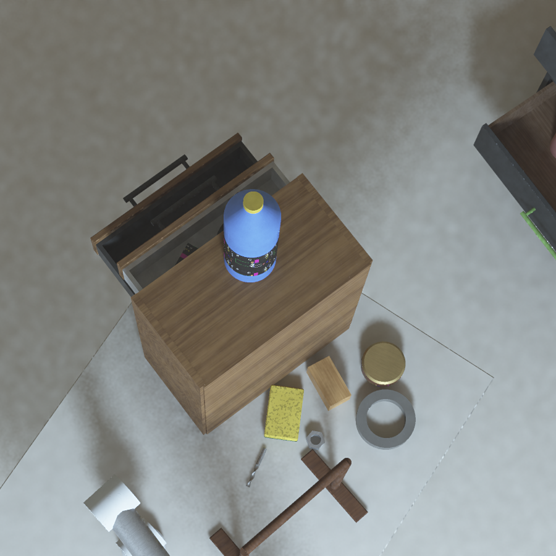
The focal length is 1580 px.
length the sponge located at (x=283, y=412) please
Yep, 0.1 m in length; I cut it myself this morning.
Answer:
0.1 m
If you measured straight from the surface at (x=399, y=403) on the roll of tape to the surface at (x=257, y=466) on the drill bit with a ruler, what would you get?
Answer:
About 0.29 m
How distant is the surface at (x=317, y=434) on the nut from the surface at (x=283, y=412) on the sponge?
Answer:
About 0.07 m
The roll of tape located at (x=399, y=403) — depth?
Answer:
About 2.96 m
